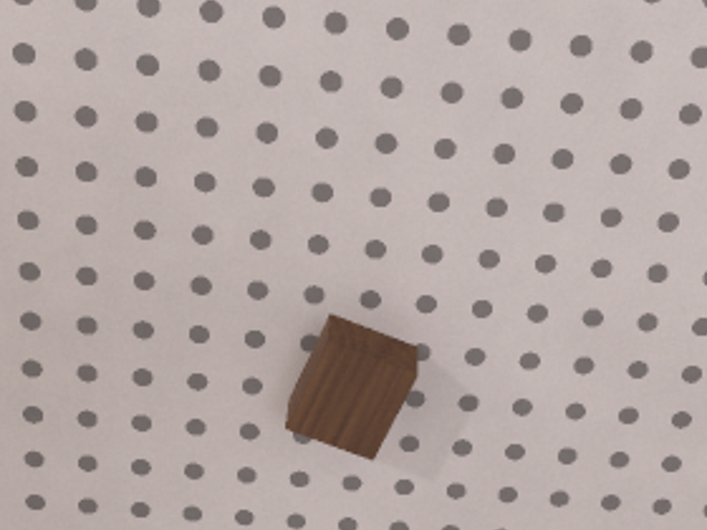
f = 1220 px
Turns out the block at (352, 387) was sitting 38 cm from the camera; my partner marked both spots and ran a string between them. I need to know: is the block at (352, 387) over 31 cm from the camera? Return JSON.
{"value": true}
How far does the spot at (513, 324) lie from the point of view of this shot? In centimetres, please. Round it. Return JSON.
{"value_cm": 39}
